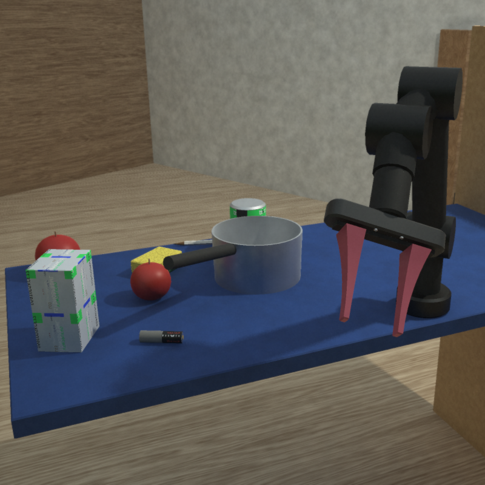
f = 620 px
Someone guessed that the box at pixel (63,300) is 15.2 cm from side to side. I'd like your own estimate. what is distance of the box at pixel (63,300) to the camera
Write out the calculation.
Physical size ≈ 9.7 cm
Endpoints: (31, 304), (95, 297)
Size in the image = √((95 − 31)² + (304 − 297)²) = 64 px
Depth = focal length × physical size ÷ size in the image = 620 × 9.7 ÷ 64 = 94.0 cm
